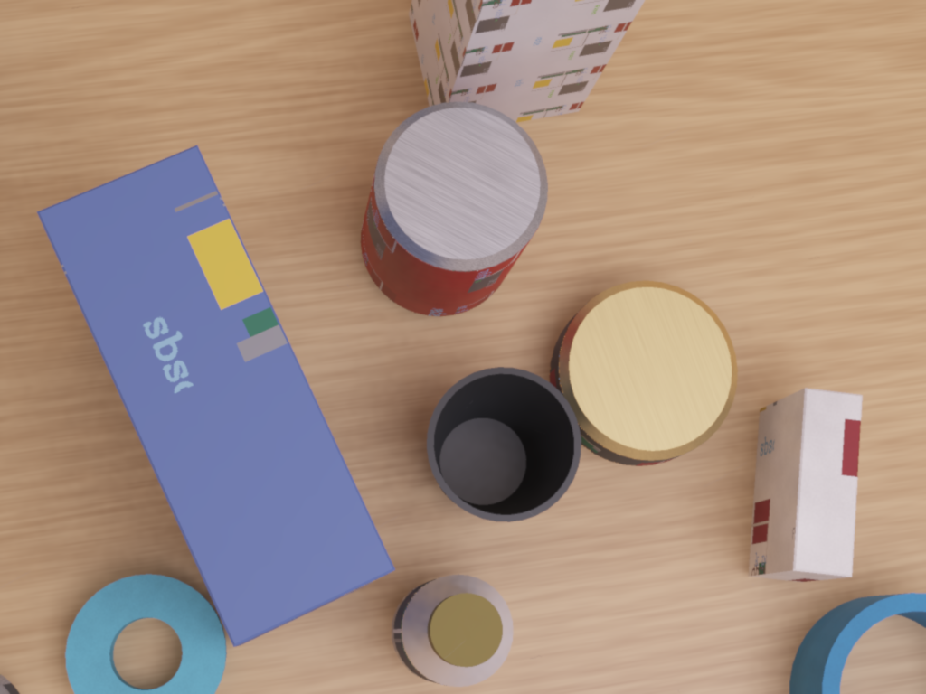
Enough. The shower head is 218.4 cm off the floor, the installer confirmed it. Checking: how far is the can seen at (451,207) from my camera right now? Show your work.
Real size ≈ 7.1 cm
Endpoints: (377, 160), (519, 255)
Apparent size = √((519 - 377)² + (255 - 160)²) = 171 px
Focal length ≈ 1680 px
Depth = focal length · real size / apparent size = 1680 · 7.1 / 171 = 69.8 cm
